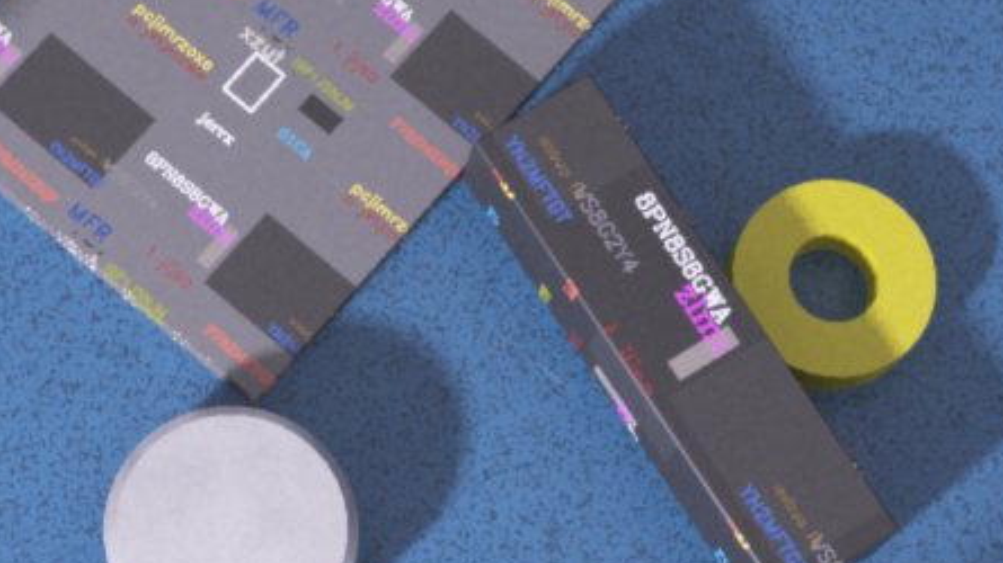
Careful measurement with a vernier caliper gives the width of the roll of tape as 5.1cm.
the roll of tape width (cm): 5.1
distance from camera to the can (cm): 91.1
